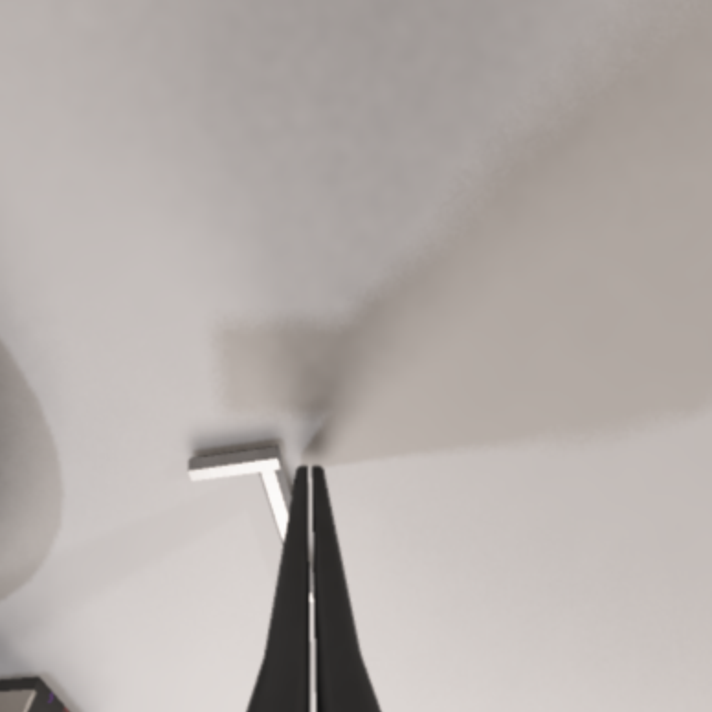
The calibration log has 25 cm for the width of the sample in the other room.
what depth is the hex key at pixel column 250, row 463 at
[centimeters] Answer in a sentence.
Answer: Relative to the camera, the hex key at pixel column 250, row 463 sits at a depth of 13.6 cm.
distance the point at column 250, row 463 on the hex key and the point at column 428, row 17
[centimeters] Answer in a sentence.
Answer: Between the point at column 250, row 463 on the hex key and the point at column 428, row 17, the distance is 11 cm.
